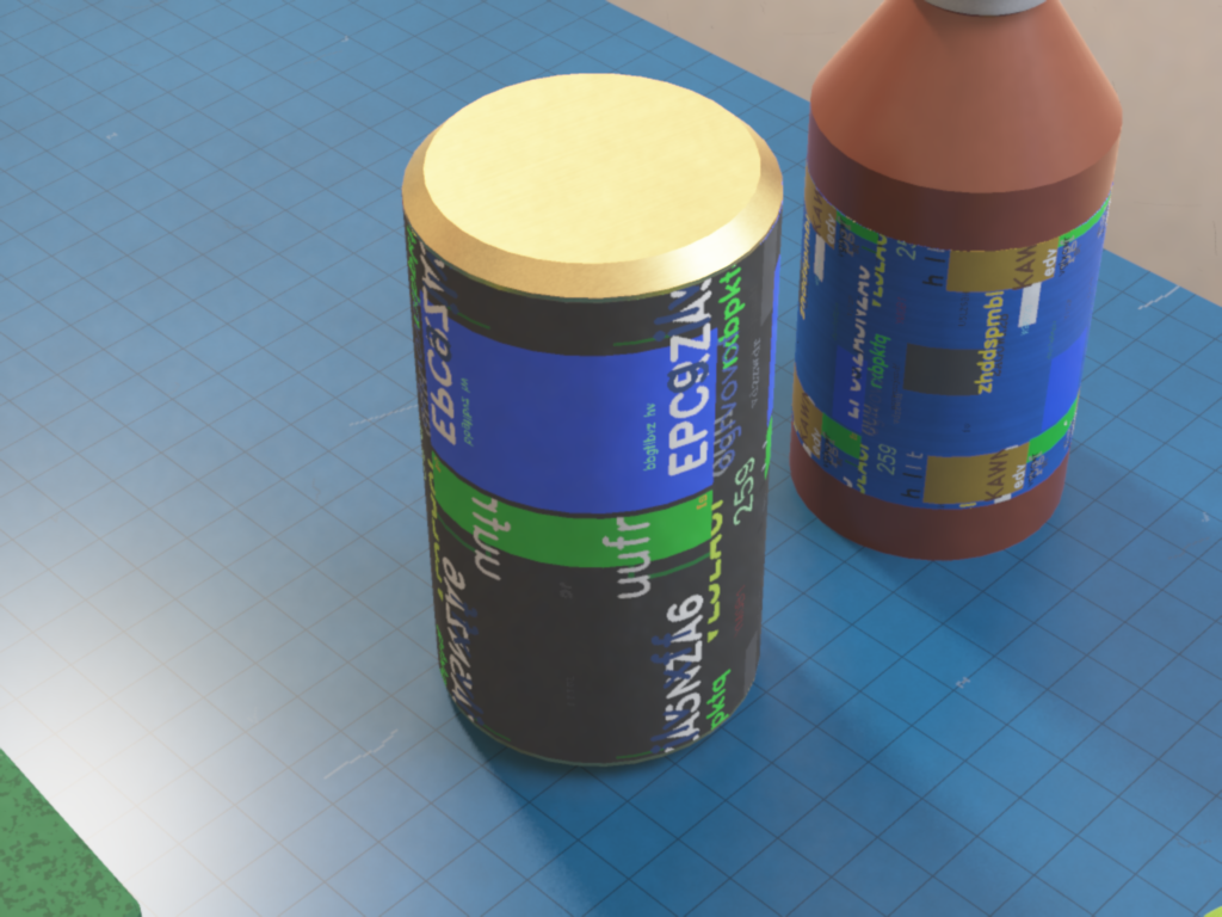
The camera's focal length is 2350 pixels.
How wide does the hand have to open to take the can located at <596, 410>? 6.4 centimeters wide.
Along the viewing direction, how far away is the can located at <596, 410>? Somewhere near 39.8 centimeters.
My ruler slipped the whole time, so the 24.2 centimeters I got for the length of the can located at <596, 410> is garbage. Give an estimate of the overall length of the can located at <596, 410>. About 13.3 centimeters, I think.
